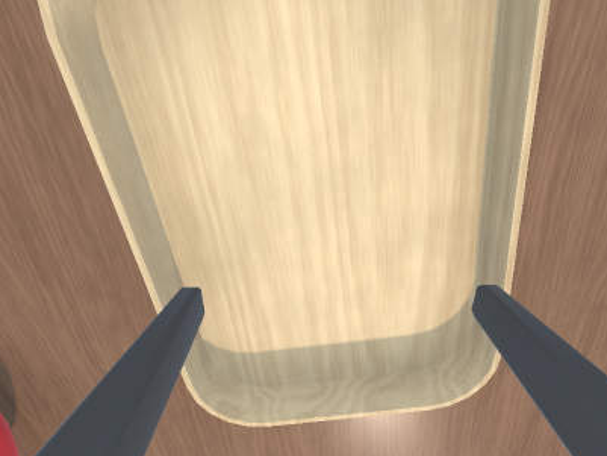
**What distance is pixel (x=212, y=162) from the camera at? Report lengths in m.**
0.173

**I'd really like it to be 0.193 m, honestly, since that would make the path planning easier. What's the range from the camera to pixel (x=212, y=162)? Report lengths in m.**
0.173

